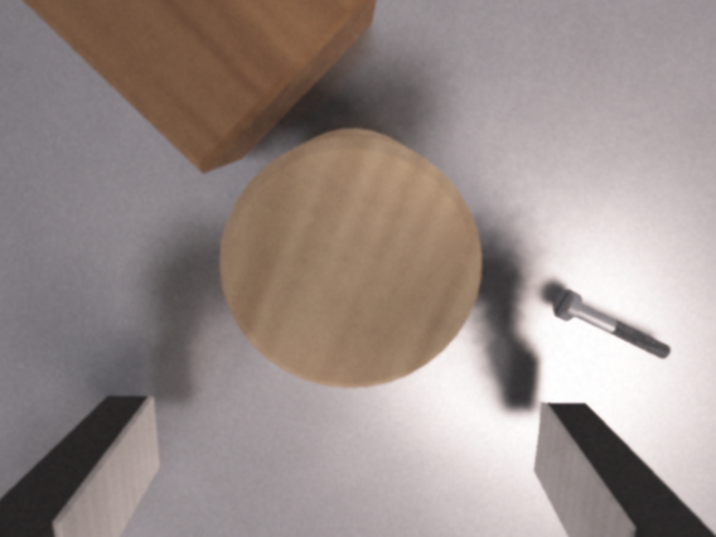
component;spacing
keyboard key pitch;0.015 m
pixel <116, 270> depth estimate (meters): 0.094
